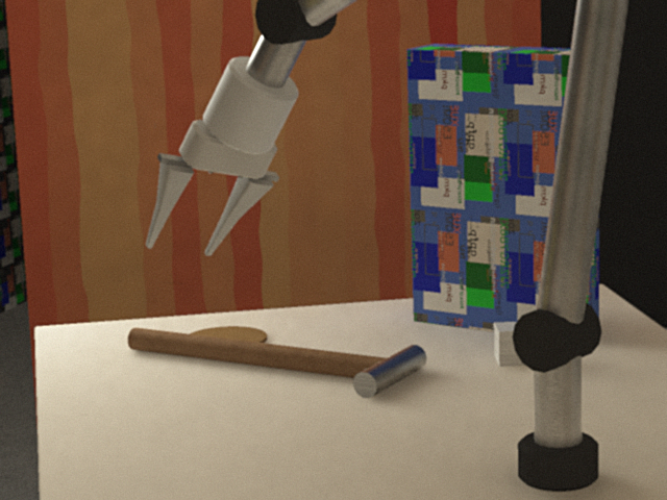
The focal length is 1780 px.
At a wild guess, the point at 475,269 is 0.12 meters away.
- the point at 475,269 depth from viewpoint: 1.98 meters.
